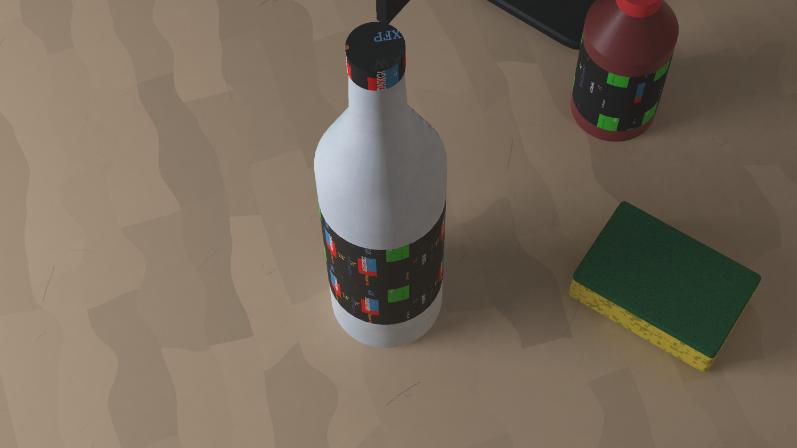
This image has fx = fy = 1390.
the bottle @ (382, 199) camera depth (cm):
76
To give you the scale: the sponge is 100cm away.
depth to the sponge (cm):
100
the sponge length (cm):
12
